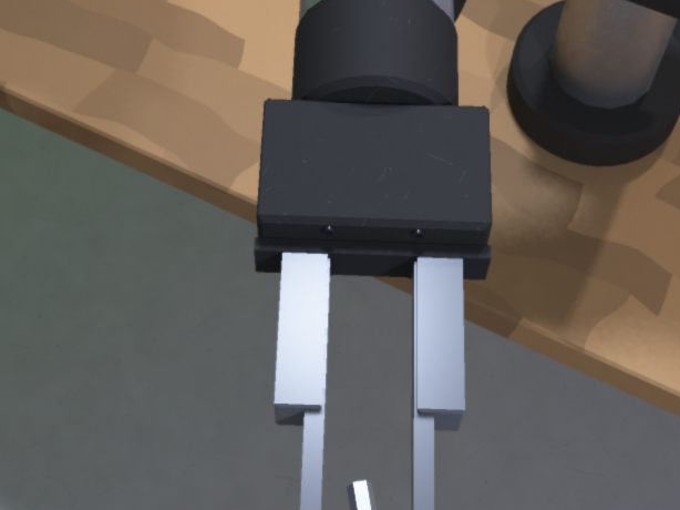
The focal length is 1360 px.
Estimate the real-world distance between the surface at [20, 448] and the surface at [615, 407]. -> About 63.1 centimeters.
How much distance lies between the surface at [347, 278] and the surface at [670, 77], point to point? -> About 70.6 centimeters.
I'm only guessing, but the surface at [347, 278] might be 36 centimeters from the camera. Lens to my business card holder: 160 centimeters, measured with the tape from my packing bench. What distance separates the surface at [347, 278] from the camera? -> About 151.8 centimeters.
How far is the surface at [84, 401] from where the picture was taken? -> About 144.5 centimeters.
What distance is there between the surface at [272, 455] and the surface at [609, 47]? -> About 74.9 centimeters.
